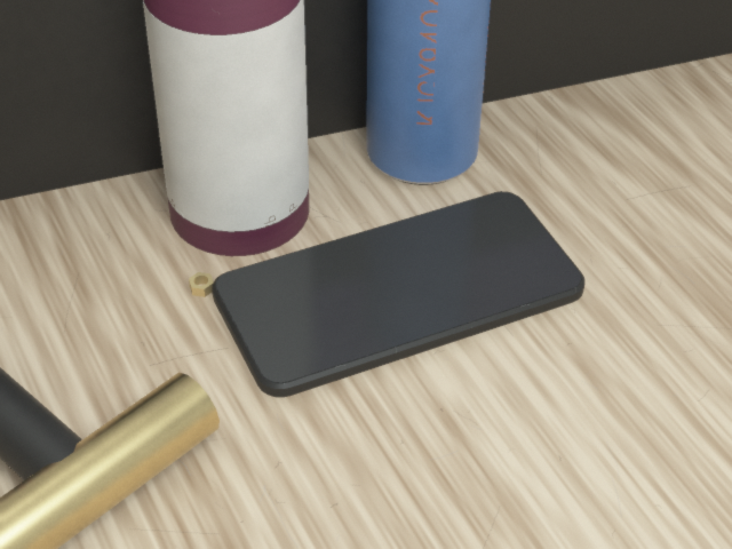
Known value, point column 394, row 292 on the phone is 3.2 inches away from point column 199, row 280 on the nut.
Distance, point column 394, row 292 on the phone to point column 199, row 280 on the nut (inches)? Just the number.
3.2
